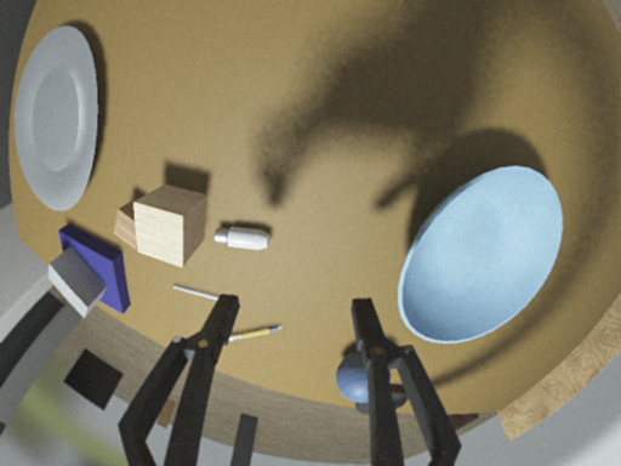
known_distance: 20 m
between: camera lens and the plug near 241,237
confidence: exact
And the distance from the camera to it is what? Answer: Roughly 19.6 centimetres. The 20 m figure must have the wrong number or unit.
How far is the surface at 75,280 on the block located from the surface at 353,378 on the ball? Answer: My estimate is 34.1 centimetres.
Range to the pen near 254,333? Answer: Looks like 26.3 centimetres.
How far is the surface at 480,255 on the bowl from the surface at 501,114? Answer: About 13.9 centimetres, straight-line.
